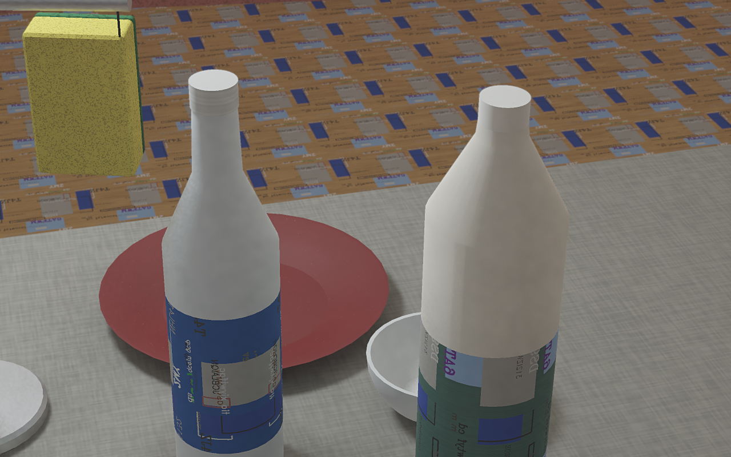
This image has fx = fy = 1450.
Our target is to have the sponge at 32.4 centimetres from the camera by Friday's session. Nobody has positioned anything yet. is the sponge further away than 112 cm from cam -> No
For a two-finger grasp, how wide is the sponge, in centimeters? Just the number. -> 7.1
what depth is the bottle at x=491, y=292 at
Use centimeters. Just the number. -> 86.3
